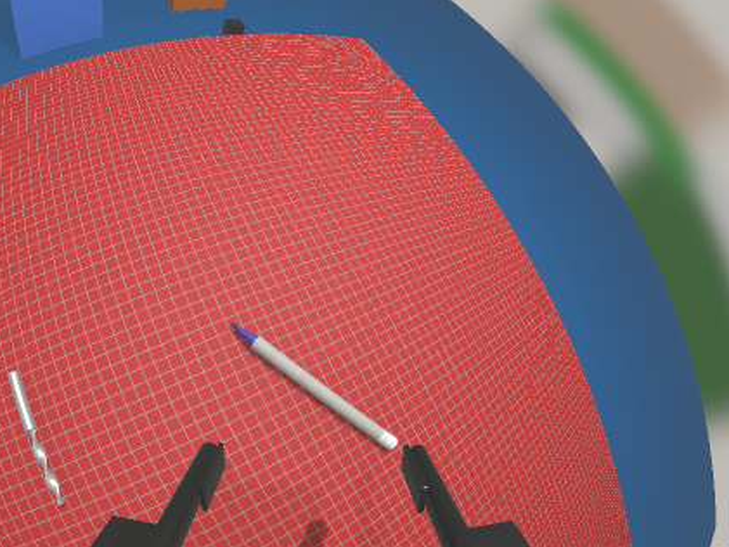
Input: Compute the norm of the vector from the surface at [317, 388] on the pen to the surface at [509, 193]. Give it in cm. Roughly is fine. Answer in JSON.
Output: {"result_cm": 203}
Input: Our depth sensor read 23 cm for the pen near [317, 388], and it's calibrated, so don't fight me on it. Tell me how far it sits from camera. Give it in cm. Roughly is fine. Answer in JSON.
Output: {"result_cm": 23}
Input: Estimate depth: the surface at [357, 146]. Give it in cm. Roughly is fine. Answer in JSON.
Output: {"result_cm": 37}
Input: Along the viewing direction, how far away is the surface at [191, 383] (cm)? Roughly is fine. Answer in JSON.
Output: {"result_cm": 20}
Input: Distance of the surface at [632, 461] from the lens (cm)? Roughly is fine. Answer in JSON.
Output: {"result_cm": 162}
